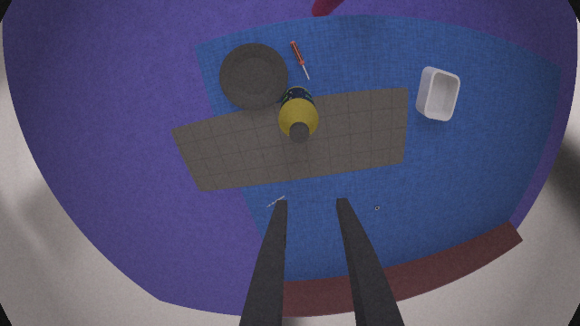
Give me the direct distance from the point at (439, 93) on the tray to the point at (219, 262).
about 246.2 cm

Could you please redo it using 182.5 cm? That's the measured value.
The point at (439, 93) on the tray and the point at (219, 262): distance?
182.5 cm

